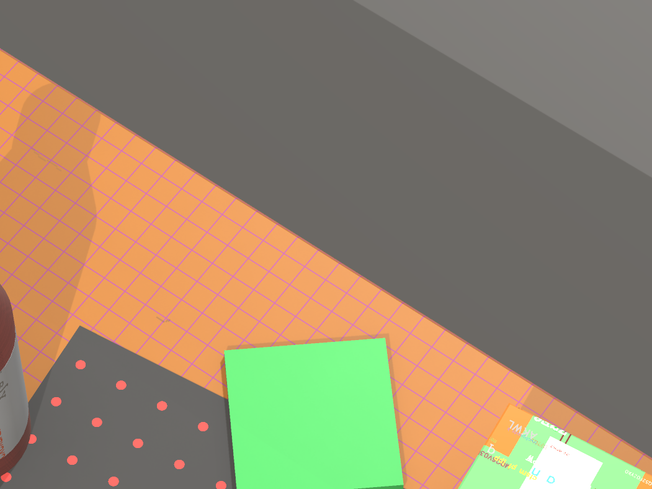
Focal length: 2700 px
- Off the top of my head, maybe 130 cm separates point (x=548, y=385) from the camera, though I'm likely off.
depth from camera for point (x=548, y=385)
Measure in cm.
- 175 cm
